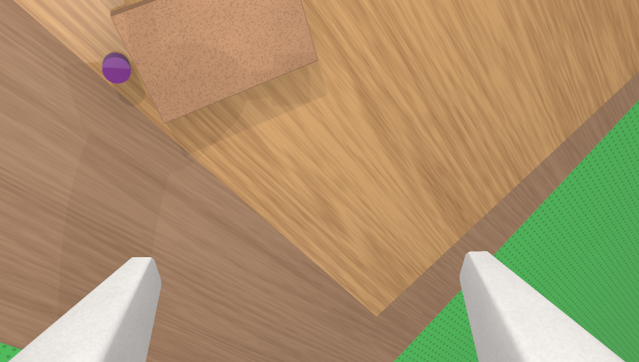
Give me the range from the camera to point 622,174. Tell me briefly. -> 185.4 cm or so.
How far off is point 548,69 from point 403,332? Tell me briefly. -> Looks like 30.4 cm.
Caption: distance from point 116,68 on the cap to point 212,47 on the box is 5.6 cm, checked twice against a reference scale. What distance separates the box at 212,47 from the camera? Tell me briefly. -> Depth: 27.7 cm.
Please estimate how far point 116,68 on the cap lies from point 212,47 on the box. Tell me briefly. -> It's 5.6 cm, as stated.
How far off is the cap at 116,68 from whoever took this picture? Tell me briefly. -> The camera is 27.2 cm from the cap at 116,68.
